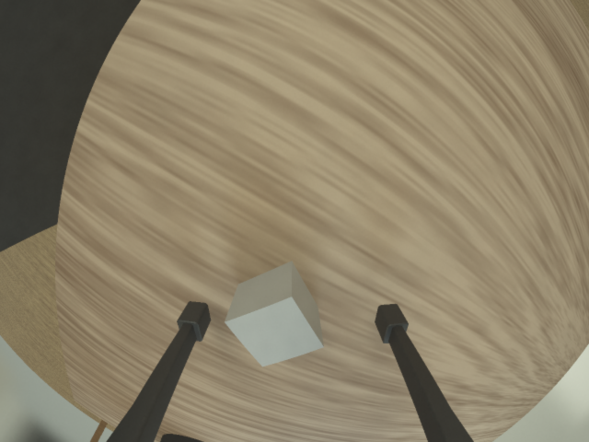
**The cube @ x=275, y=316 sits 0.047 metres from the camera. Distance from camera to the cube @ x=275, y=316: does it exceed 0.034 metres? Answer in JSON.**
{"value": true}

